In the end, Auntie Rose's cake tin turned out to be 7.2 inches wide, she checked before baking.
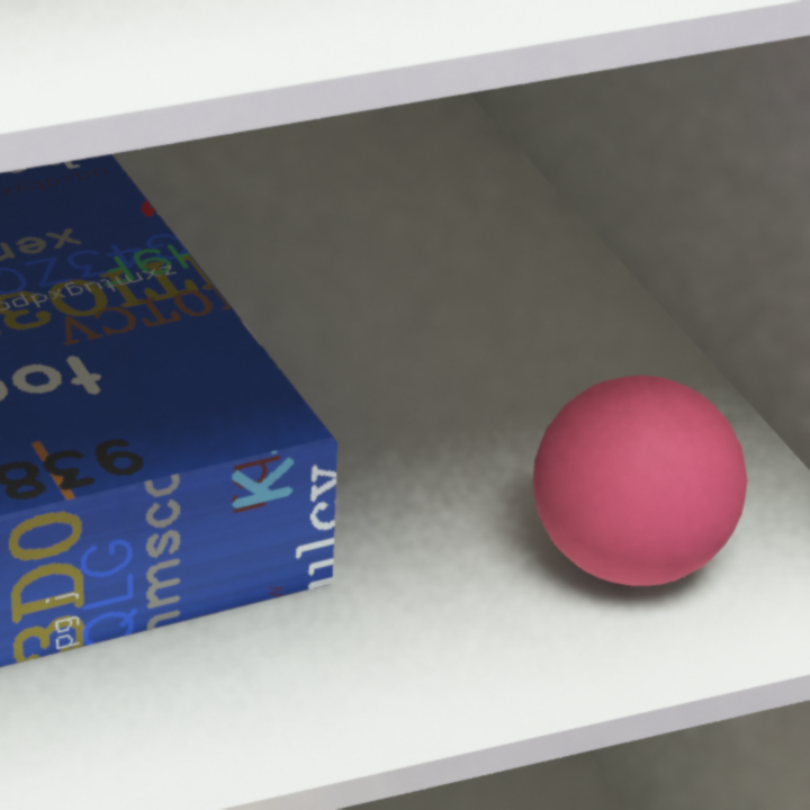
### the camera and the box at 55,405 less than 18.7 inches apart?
no

